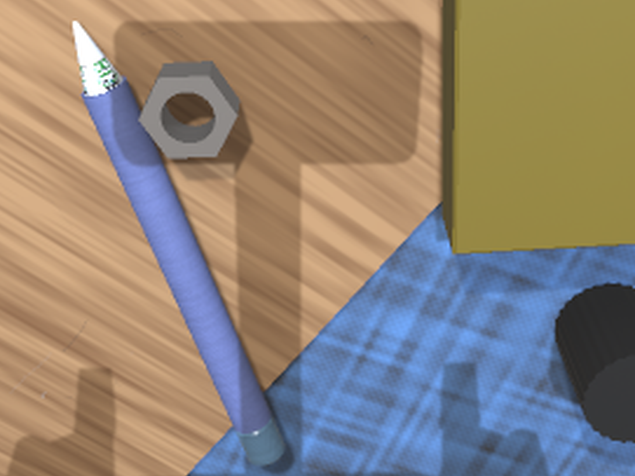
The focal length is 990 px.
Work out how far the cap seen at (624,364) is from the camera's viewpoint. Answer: 23.2 centimetres.
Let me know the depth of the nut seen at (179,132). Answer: 22.8 centimetres.
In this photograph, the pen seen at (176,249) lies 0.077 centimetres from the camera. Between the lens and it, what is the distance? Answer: Roughly 23.7 centimetres. The 0.077 centimetres figure must have the wrong number or unit.
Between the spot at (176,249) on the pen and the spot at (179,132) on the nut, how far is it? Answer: 2.9 centimetres.
